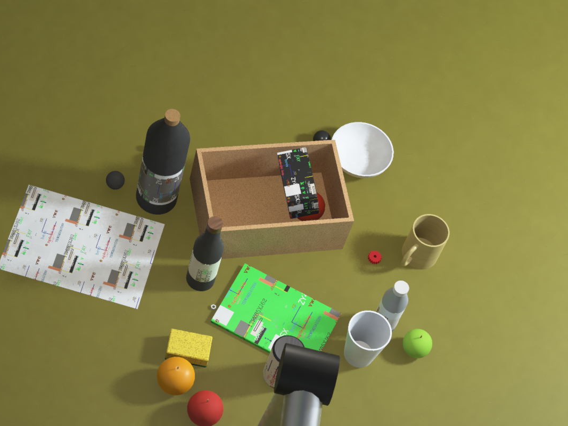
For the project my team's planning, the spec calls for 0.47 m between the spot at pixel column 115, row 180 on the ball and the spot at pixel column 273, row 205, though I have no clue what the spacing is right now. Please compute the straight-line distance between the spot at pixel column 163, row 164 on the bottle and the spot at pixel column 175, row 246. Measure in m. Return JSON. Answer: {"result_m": 0.22}
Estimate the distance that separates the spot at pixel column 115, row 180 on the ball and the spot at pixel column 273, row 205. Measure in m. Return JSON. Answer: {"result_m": 0.34}
